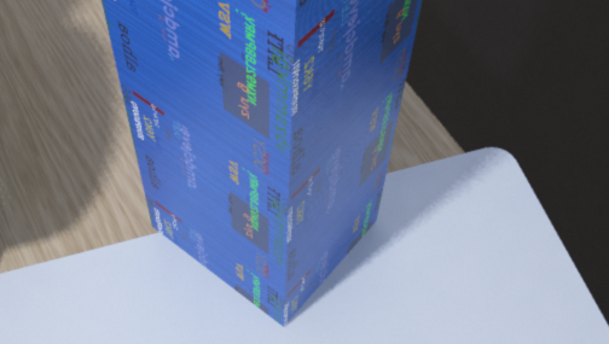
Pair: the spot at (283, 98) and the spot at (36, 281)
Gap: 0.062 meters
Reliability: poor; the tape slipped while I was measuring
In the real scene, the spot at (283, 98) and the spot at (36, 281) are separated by 0.187 meters, point to point.
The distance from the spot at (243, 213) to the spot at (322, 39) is 0.1 meters.
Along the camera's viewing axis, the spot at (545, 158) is 0.839 meters out.
